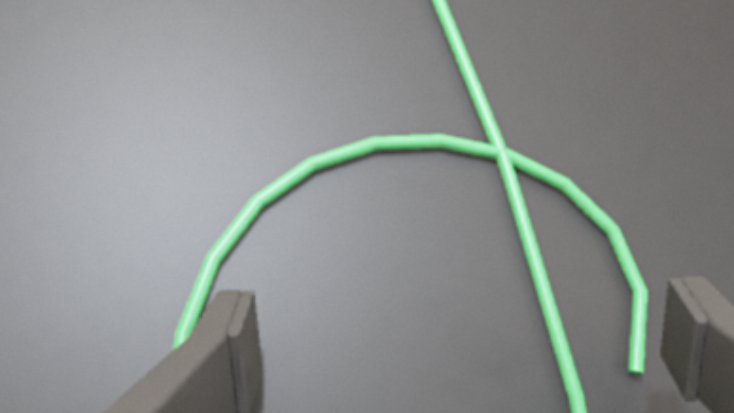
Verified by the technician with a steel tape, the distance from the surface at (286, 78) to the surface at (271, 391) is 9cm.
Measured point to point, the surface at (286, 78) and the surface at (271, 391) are 9cm apart.
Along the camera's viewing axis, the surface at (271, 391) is 20cm out.
